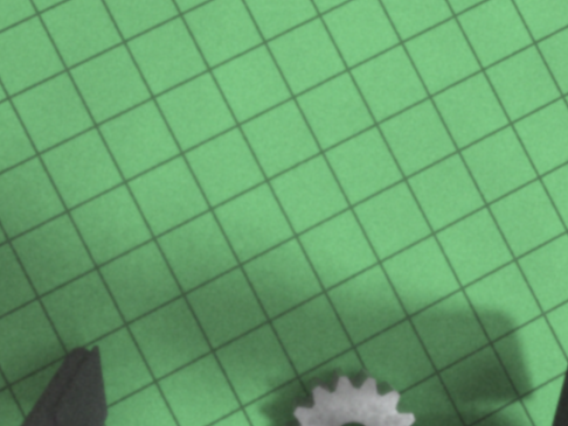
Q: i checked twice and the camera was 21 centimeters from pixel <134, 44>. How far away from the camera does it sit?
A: 21 centimeters.
